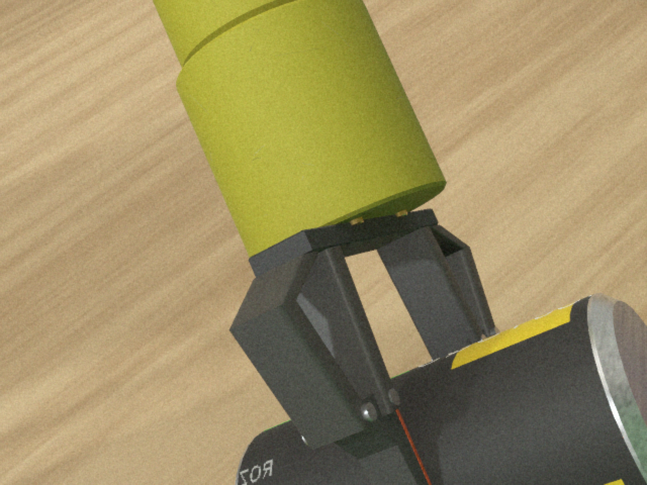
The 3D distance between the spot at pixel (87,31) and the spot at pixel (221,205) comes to 0.14 meters.
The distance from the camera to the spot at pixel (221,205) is 0.46 meters.
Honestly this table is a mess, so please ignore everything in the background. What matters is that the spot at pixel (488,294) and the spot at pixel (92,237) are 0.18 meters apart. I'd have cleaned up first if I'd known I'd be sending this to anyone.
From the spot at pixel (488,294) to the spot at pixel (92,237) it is 0.18 meters.
